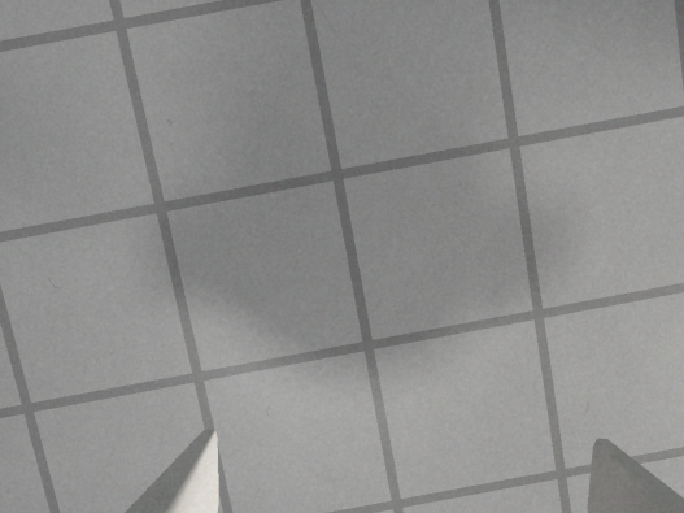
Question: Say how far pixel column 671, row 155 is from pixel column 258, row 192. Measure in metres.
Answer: 0.121

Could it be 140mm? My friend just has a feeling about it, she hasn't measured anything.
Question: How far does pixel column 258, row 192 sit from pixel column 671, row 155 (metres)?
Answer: 0.121

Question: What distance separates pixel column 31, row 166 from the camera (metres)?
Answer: 0.175

